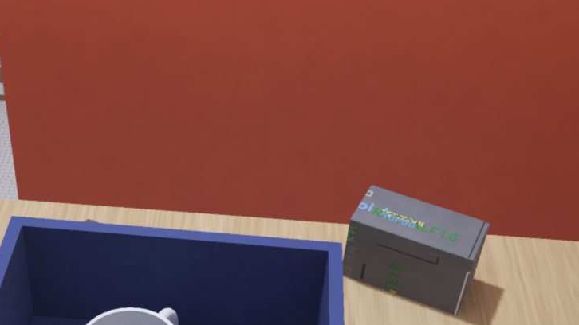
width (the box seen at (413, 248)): 12.9 cm
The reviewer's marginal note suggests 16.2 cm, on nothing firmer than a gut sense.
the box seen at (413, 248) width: 12.9 cm
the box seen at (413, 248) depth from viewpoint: 92.9 cm
